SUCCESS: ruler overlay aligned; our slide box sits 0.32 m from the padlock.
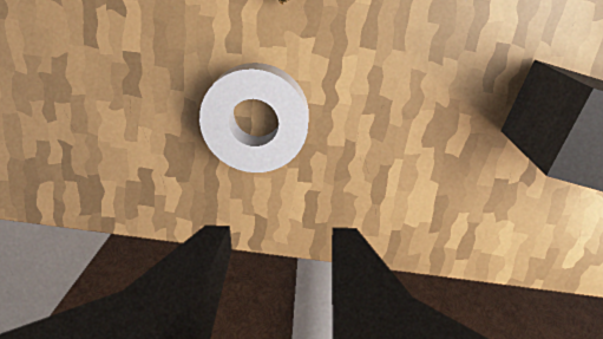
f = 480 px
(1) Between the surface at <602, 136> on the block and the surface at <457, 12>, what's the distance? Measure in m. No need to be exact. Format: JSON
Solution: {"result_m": 0.11}
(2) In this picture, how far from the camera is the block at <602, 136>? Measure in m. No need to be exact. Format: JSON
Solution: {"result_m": 0.24}
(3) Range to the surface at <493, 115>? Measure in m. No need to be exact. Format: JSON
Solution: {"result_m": 0.32}
